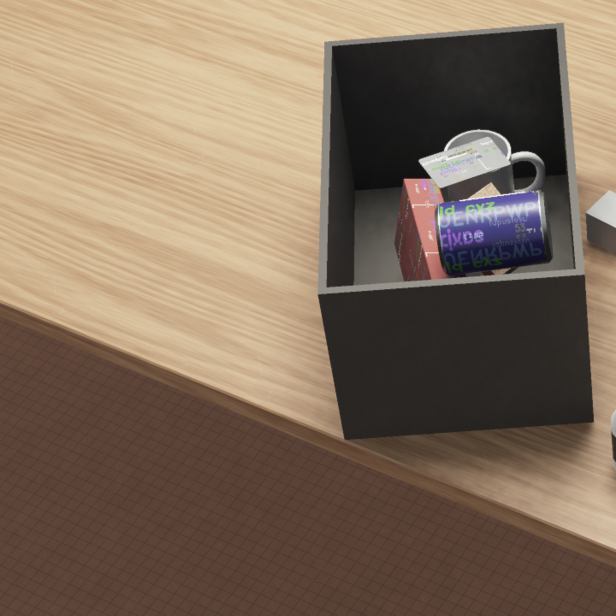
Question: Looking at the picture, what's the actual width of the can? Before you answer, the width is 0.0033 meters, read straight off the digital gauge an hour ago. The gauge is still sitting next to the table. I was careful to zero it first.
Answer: Roughly 0.07 meters. The 0.0033 meters figure must have the wrong number or unit.

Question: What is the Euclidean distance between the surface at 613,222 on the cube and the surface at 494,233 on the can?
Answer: ~0.28 meters

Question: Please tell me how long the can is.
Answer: ~0.11 meters

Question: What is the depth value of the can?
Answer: ~2.3 meters

